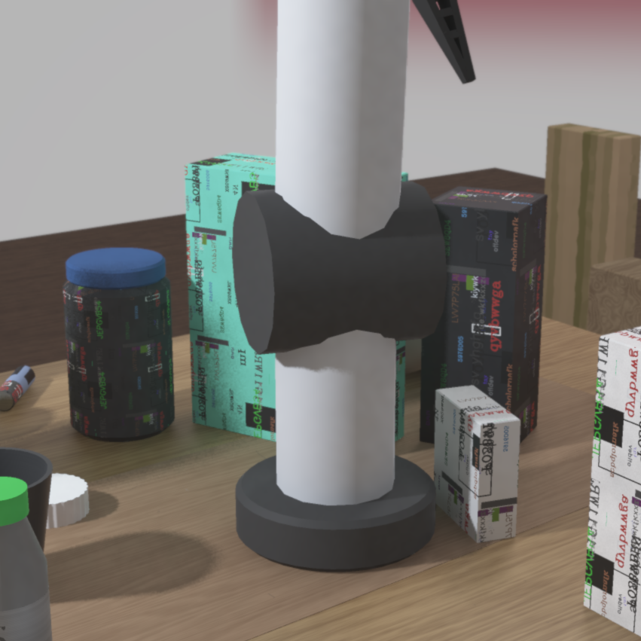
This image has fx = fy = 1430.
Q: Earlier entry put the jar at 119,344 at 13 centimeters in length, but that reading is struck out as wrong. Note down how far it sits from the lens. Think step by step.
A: Real size ≈ 15.2 cm
Edges: (114, 247), (125, 441)
Size in the image = √((125 - 114)² + (441 - 247)²) = 194 px
Distance from the camera = focal length × real size / size in the image = 1430 × 15.2 / 194 = 112.0 cm
